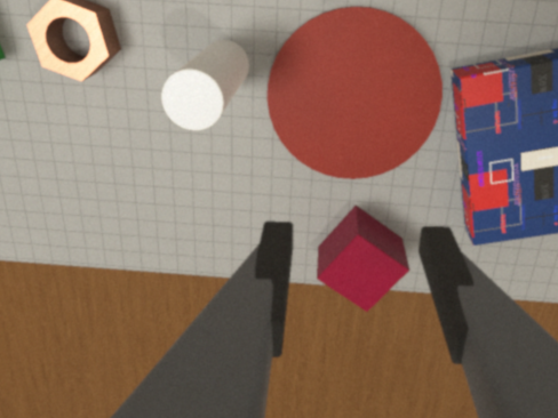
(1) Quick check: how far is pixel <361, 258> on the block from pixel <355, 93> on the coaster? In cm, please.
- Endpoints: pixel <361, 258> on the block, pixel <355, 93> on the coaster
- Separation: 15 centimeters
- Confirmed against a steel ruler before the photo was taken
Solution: 15 cm.
